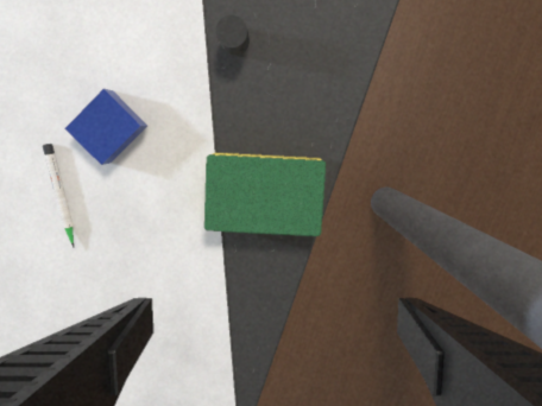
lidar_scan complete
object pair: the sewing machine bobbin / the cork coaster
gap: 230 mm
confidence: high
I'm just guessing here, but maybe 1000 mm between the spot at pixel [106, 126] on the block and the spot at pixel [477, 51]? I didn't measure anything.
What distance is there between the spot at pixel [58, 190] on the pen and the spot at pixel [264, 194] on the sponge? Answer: 169 mm.
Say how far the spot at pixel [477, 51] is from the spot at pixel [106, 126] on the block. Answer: 1158 mm.
